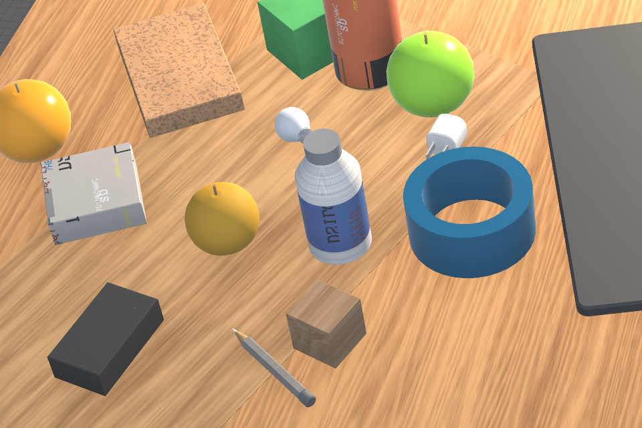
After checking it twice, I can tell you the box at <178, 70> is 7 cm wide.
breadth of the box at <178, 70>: 7 cm
